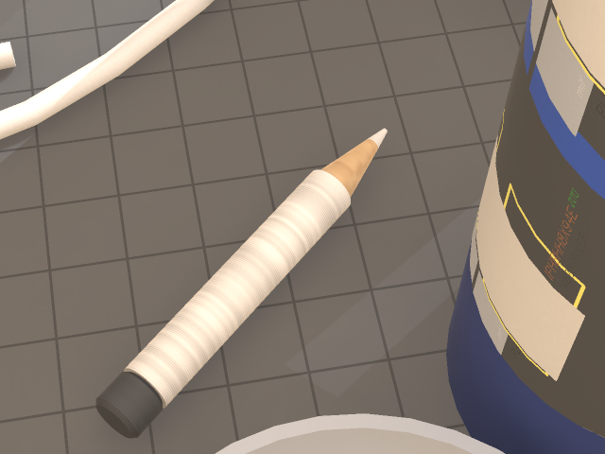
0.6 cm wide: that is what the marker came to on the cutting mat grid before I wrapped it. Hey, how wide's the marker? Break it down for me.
True size ≈ 0.6 cm (given)
There's nothing to calculate: the width is 0.6 cm.
